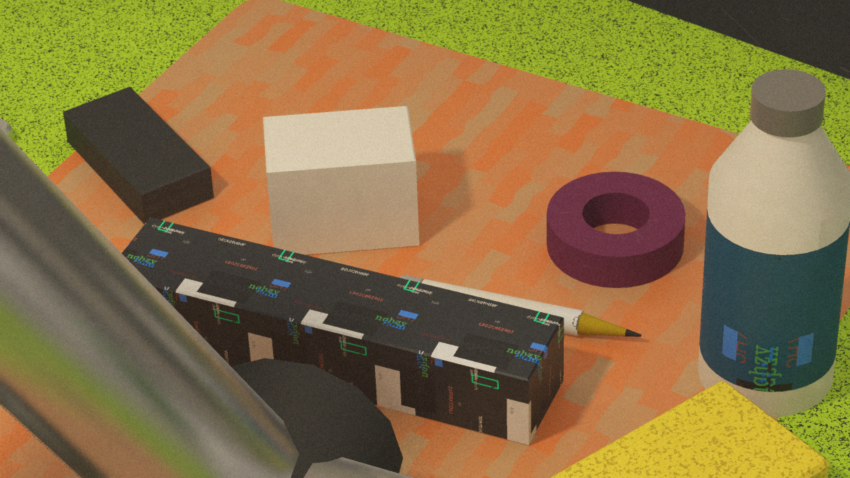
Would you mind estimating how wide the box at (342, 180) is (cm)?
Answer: 7
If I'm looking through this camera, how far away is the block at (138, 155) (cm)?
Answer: 115.1
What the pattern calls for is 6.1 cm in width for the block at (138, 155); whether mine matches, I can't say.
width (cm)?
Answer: 4.3
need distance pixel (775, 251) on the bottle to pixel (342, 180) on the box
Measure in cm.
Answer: 22.8
